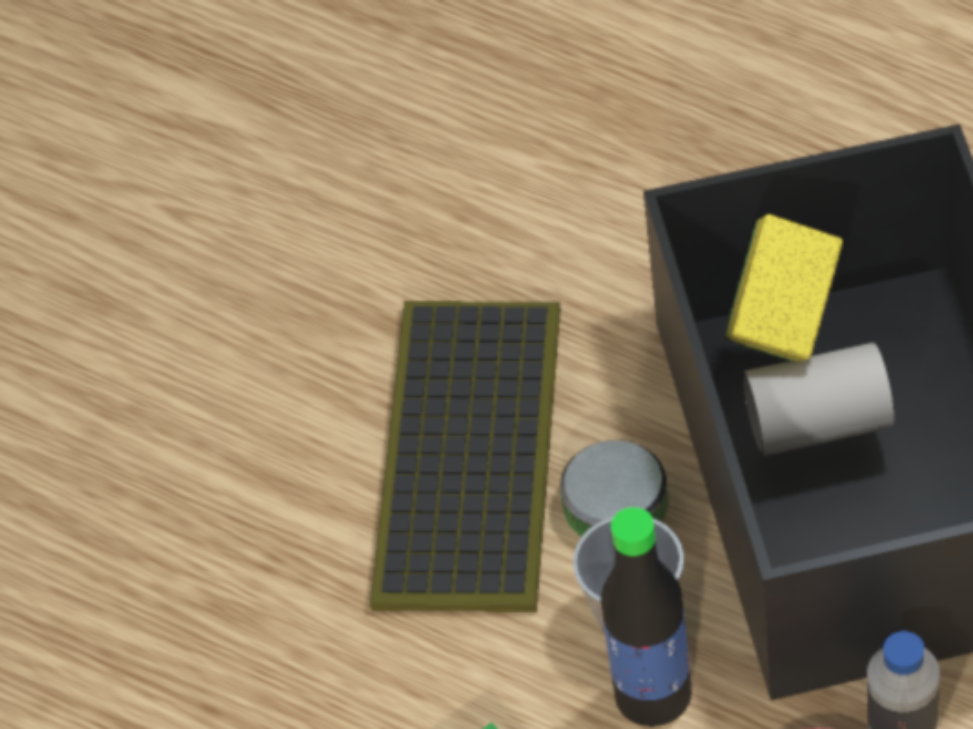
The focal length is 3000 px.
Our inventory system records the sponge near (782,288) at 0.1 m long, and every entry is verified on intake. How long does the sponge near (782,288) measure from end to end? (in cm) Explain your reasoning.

Real size ~ 10.0 cm (from the question)
There's nothing to calculate: the length is 10.0 cm.
